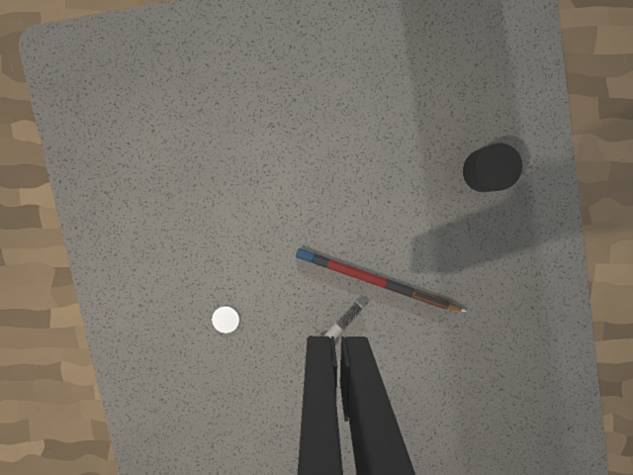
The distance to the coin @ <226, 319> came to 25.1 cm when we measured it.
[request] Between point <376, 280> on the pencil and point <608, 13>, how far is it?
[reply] 25 cm
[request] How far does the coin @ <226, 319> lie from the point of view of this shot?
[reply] 25.1 cm
